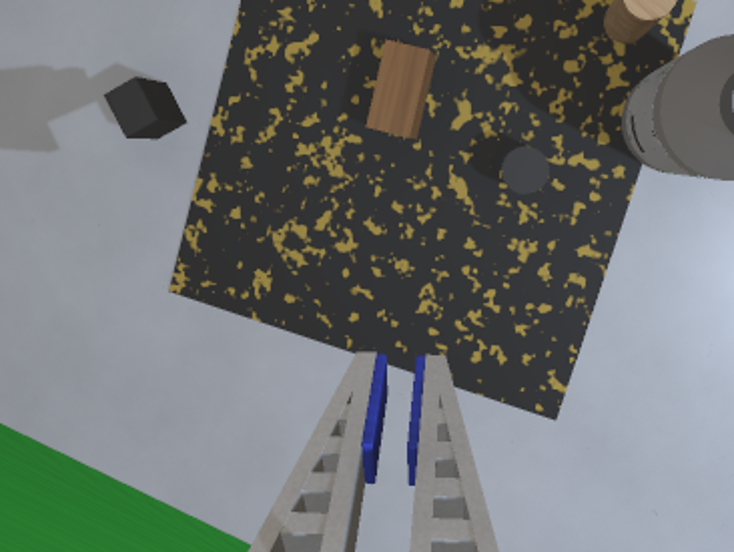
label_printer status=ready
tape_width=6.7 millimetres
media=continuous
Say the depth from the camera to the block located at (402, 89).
317 millimetres
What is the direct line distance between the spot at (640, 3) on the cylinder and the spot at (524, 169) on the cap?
99 millimetres
